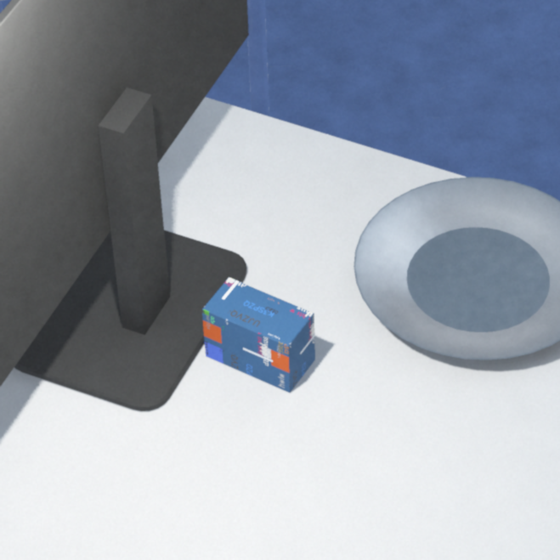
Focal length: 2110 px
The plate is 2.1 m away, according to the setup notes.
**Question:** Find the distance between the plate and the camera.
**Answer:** 2.1 m

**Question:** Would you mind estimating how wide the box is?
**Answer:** ~0.08 m

